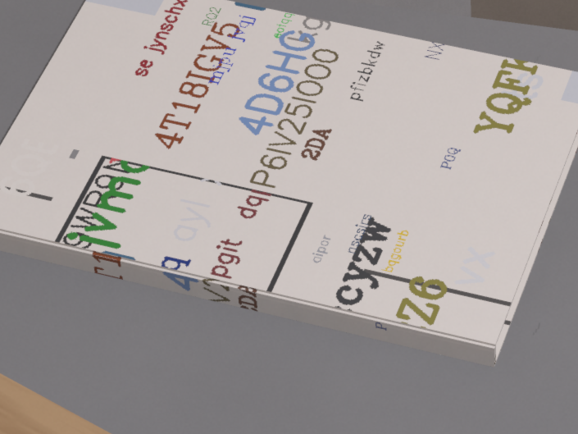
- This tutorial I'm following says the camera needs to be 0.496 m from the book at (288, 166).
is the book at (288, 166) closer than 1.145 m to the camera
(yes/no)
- yes
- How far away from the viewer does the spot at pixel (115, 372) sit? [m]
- 0.879 m
